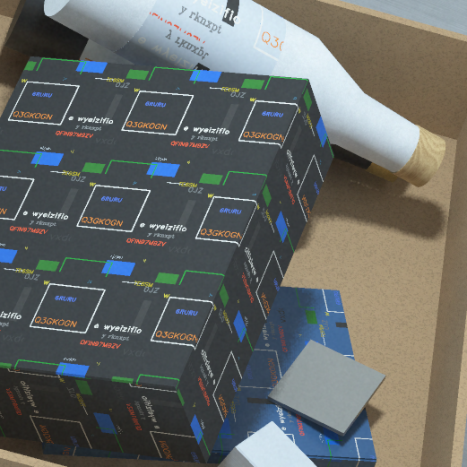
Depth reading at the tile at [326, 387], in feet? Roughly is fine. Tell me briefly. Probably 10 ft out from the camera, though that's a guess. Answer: The tile at [326, 387] is at a depth of 6 ft.
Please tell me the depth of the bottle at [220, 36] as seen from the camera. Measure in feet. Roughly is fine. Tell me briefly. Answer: The bottle at [220, 36] has a depth from the camera of 6 ft.
